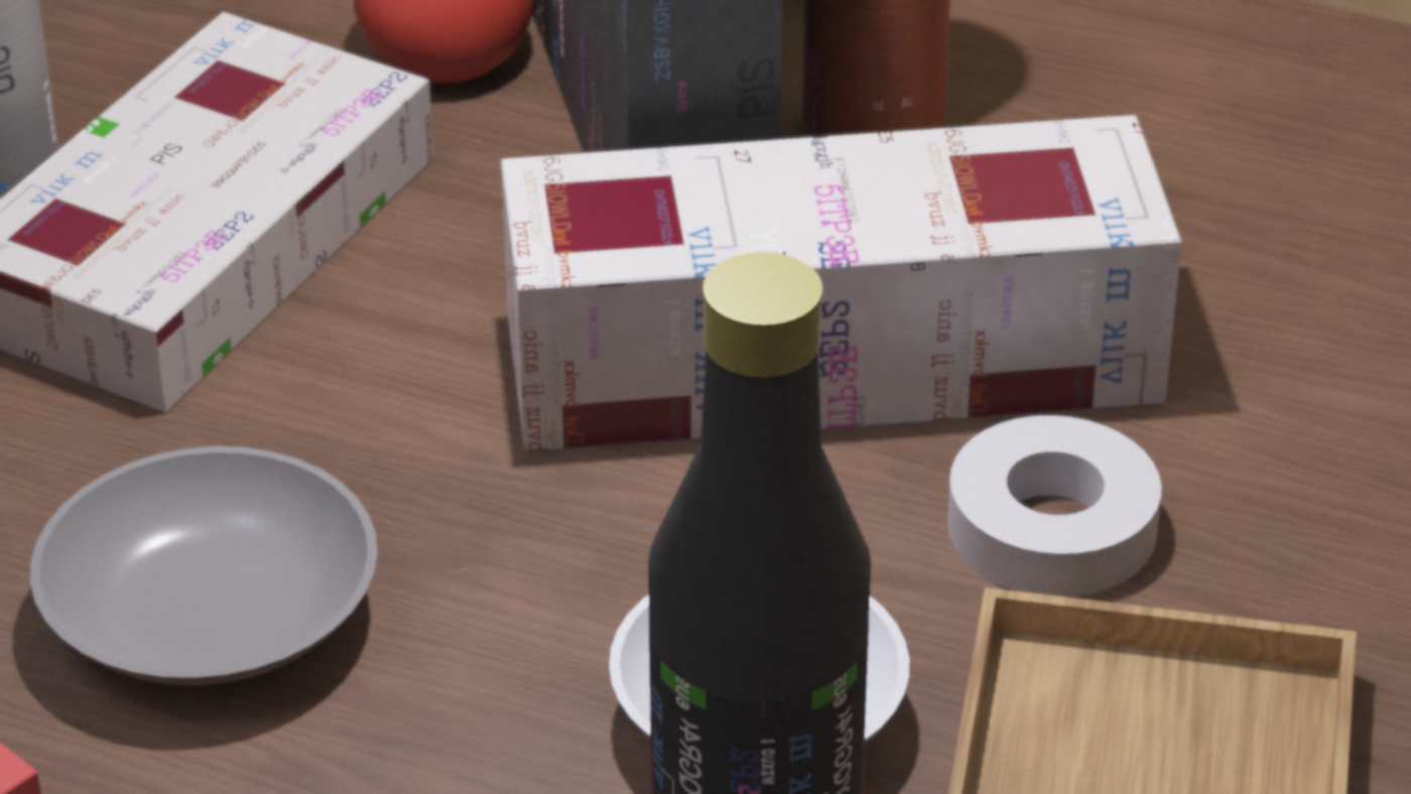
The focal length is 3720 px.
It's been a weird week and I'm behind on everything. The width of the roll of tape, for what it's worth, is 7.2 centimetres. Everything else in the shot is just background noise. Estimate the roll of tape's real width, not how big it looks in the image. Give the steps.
Physical size ≈ 7.2 cm (from the question)
So the width is 7.2 cm.
